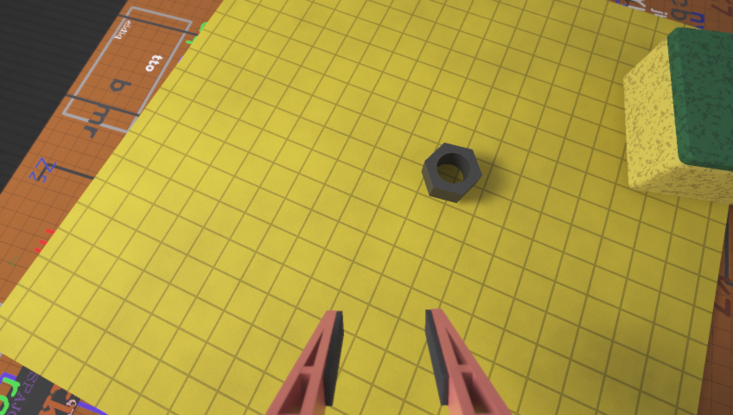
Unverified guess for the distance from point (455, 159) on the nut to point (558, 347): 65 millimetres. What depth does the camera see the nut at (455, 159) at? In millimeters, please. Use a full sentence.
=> Measured from the camera, the nut at (455, 159) is 185 millimetres away.
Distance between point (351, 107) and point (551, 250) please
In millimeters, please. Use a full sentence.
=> Measured point to point, point (351, 107) and point (551, 250) are 132 millimetres apart.
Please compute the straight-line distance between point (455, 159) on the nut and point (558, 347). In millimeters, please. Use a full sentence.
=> The segment joining point (455, 159) on the nut and point (558, 347) has a length of 103 millimetres.
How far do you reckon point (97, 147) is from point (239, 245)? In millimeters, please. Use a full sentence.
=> Taking depth into account, point (97, 147) and point (239, 245) are 107 millimetres apart.
